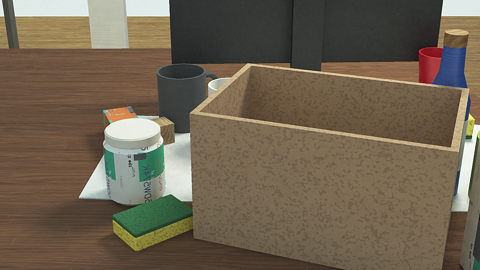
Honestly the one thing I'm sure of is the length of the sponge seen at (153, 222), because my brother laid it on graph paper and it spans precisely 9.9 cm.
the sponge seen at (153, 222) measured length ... 9.9 cm
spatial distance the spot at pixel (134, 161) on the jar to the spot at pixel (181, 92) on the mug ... 25.5 cm
